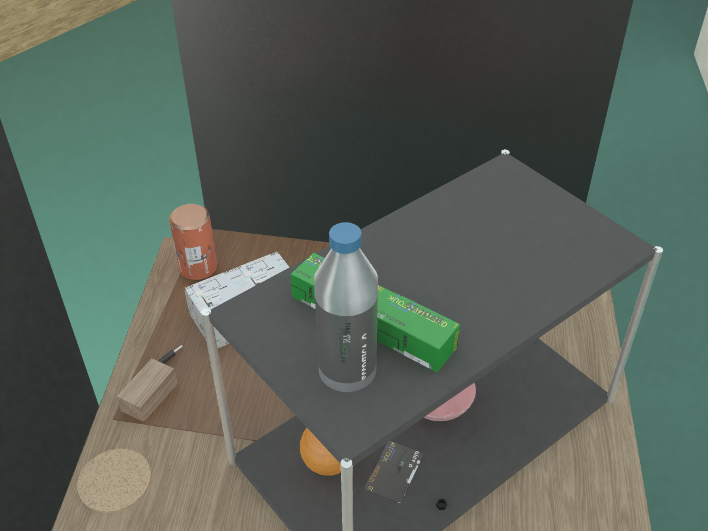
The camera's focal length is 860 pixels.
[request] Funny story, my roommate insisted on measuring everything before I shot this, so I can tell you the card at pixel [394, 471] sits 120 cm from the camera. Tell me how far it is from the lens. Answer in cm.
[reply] The answer is 120 cm.
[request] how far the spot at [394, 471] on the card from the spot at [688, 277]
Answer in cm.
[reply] Straight line: 167 cm.
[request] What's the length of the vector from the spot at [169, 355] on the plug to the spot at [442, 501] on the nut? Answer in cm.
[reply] 49 cm
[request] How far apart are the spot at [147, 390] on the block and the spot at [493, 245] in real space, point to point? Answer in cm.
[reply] It comes to 55.8 cm.
